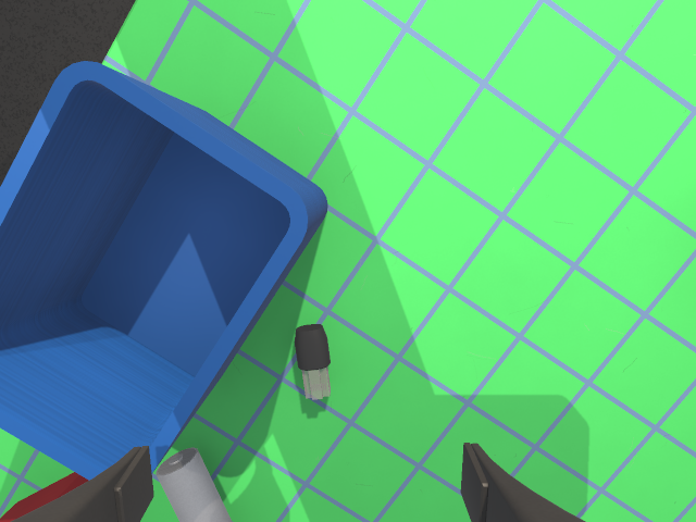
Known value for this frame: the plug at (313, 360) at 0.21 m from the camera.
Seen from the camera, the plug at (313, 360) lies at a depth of 0.21 m.
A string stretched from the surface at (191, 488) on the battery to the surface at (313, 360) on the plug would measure 0.084 m.
